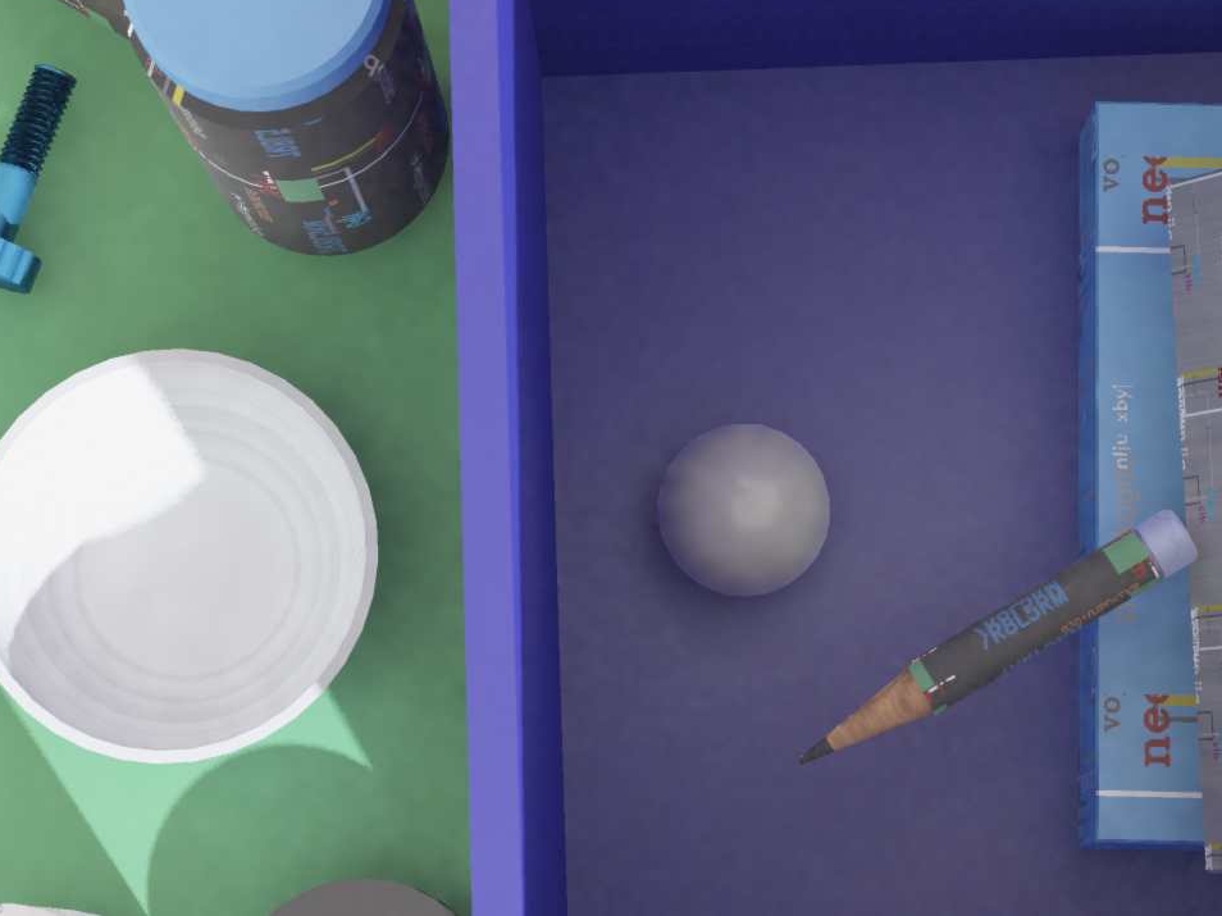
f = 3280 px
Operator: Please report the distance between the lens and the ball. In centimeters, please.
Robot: Roughly 79.4cm.
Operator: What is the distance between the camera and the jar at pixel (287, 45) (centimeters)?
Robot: Roughly 70.4cm.
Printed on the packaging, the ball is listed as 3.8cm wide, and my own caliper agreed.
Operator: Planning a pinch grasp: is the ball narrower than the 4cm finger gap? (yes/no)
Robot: Yes.
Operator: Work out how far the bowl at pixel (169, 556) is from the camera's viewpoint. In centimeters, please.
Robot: Roughly 75.7cm.
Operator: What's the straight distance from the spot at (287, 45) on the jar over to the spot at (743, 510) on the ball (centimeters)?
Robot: Roughly 15.4cm.
